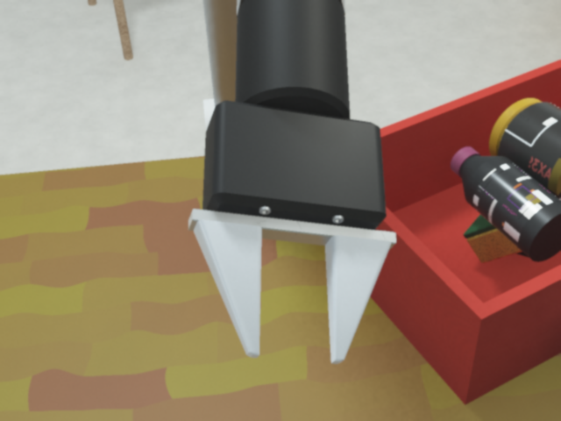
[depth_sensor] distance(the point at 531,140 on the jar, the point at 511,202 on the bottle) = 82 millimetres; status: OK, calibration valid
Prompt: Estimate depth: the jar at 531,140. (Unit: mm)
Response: 820

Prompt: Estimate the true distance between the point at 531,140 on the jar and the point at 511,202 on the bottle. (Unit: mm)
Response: 82

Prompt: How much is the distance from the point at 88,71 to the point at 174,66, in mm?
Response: 253

